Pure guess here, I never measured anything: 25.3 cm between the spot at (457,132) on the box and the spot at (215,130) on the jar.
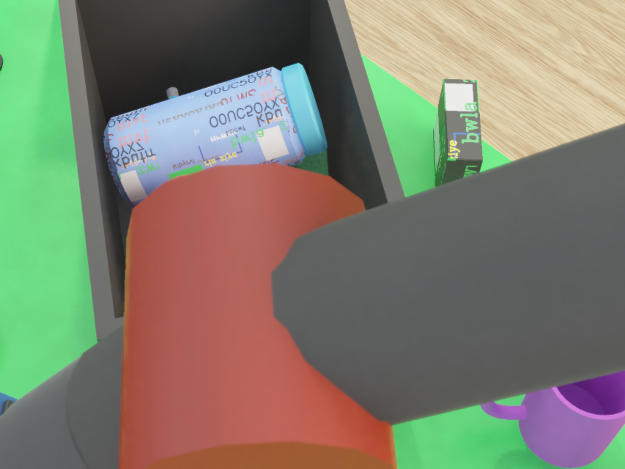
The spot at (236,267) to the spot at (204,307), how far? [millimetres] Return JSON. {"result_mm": 18}
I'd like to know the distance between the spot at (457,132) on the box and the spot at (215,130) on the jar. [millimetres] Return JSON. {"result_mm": 211}
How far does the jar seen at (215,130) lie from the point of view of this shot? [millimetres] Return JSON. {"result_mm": 688}
